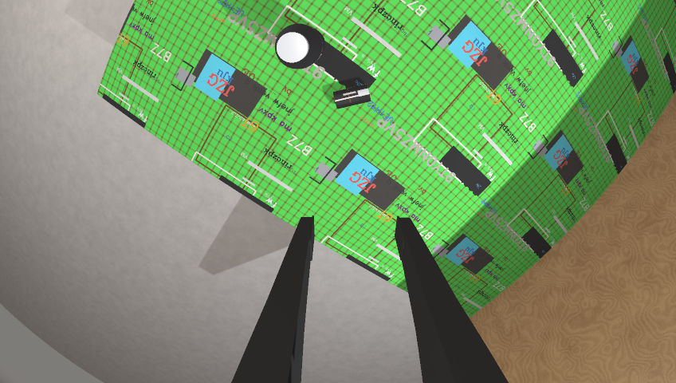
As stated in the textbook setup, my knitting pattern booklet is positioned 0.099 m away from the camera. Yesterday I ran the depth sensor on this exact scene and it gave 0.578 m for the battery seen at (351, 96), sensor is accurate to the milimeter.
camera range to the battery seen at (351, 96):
0.578 m
